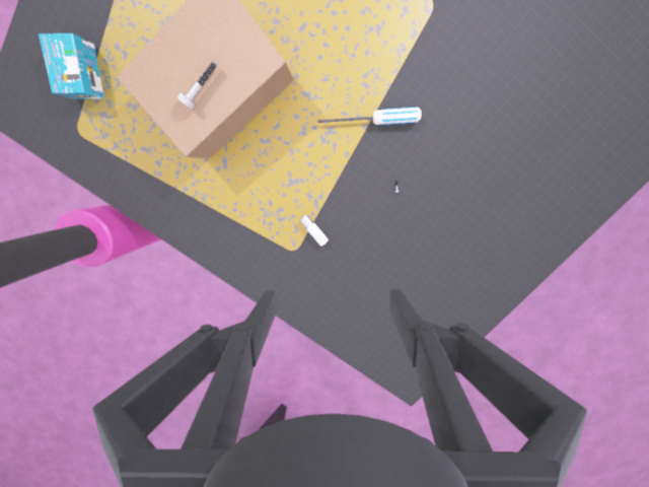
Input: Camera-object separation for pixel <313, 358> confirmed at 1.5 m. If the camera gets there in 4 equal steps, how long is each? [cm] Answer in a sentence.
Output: It works out to 37.5 cm.
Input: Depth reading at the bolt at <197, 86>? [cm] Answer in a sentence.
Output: The range from the camera to the bolt at <197, 86> is 35.3 cm.
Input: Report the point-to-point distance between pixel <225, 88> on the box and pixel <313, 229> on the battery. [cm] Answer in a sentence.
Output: The Euclidean distance from pixel <225, 88> on the box to pixel <313, 229> on the battery measures 23.6 cm.
